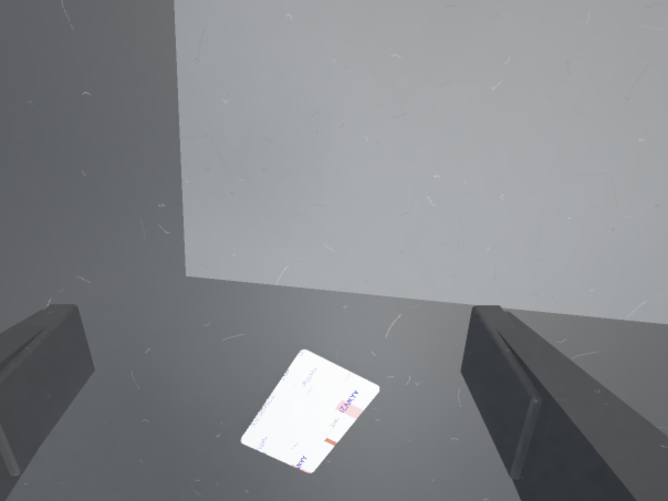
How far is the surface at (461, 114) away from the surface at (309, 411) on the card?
I'd say 18.8 cm.
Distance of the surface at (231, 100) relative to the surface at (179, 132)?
I get 2.9 cm.
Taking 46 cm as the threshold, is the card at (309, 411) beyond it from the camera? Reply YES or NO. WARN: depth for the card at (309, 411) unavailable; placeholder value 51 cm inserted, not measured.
NO.
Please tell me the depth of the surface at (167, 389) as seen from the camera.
About 25.6 cm from the camera.
